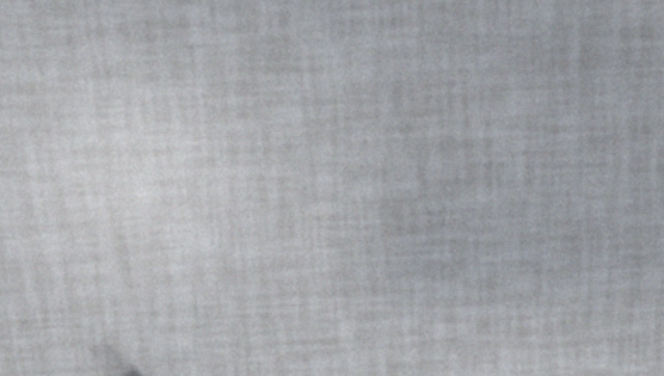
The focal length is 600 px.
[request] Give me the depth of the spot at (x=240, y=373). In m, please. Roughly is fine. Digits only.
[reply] 0.25
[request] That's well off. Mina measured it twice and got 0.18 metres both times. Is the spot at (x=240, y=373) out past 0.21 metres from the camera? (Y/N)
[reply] N
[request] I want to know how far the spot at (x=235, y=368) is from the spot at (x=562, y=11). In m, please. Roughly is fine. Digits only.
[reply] 0.14
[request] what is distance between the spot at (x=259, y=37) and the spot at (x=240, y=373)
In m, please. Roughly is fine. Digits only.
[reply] 0.1
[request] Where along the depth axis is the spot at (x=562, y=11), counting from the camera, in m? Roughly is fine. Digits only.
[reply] 0.17
